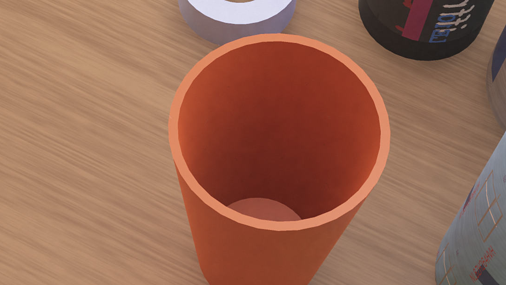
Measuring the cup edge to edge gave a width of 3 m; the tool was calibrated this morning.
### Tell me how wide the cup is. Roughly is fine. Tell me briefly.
I think there's been a mix-up: it looks like 3 in, not 3 m.

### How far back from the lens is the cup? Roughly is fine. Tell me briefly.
About 16 in.

